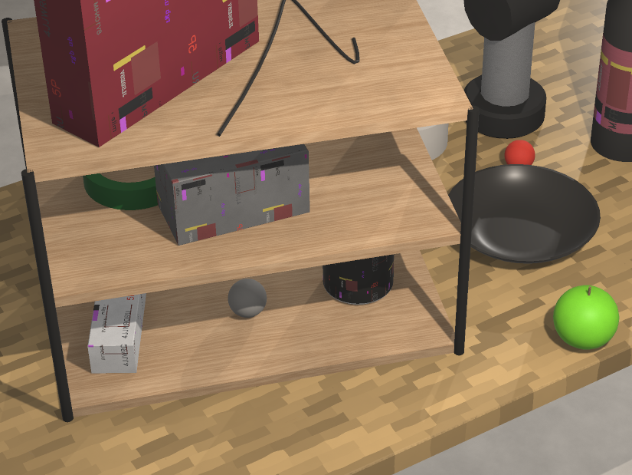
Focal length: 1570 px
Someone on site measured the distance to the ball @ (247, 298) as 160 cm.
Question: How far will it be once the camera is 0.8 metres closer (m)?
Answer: 0.8 metres

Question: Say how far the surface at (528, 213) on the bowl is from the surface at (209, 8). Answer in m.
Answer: 0.52 metres

